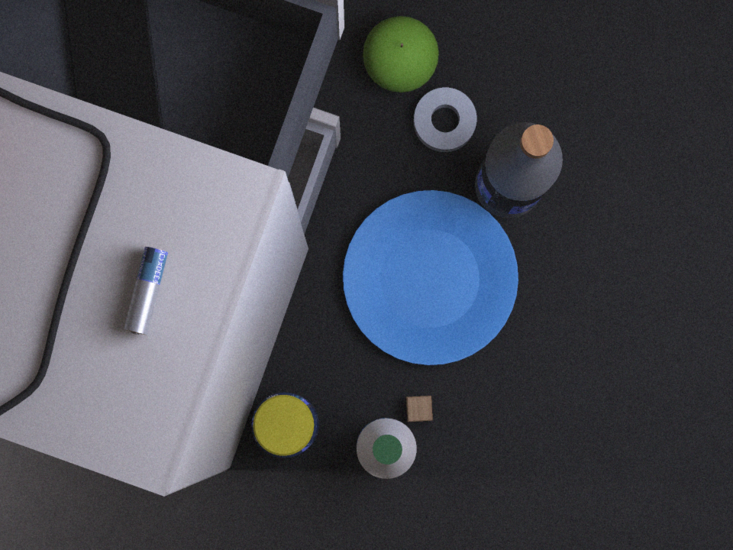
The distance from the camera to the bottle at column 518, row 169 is 5.3 feet.
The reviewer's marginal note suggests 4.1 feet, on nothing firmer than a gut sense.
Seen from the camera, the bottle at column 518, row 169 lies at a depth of 5.3 feet.
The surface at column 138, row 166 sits 4.1 feet from the camera.
